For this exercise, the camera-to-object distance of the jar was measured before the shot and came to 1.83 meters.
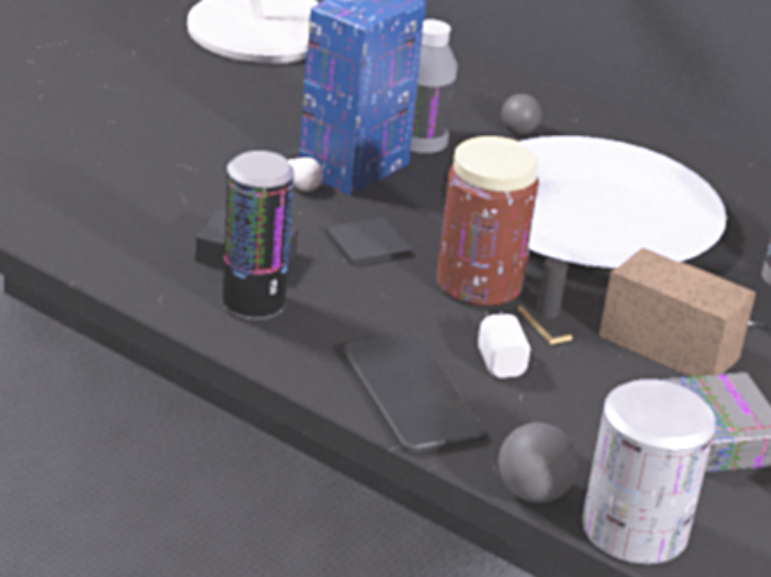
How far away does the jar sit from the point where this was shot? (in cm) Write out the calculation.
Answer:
Distance from the camera = 183.0 cm, as given
No estimate is needed, so the answer is 183.0 cm.
